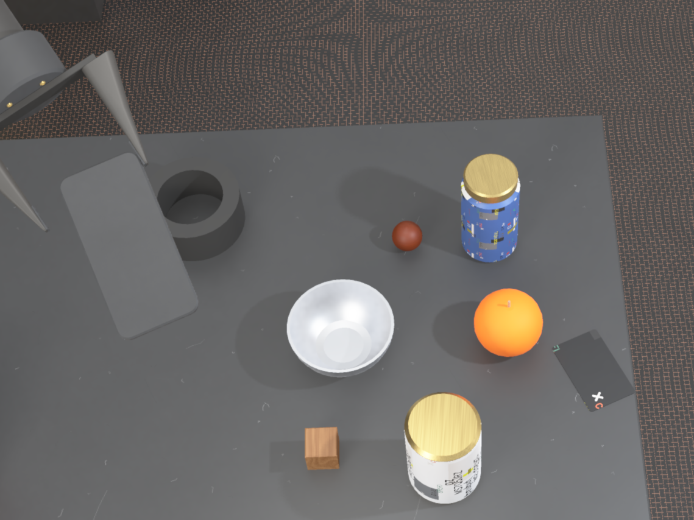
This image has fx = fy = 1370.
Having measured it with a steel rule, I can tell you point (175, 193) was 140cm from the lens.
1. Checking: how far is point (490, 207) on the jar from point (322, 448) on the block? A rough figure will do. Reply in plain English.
I get 27cm.
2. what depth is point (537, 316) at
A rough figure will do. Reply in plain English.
125cm.
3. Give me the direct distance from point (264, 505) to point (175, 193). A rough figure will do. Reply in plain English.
Straight line: 35cm.
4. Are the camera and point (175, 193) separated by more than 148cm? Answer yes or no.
no
